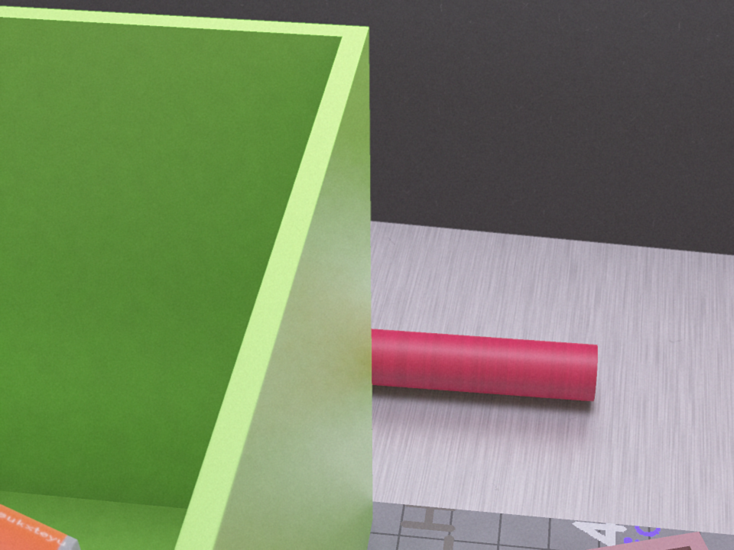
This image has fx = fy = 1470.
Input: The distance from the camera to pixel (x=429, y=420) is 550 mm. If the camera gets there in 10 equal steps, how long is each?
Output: 55 mm
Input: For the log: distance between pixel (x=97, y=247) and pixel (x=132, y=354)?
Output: around 42 mm
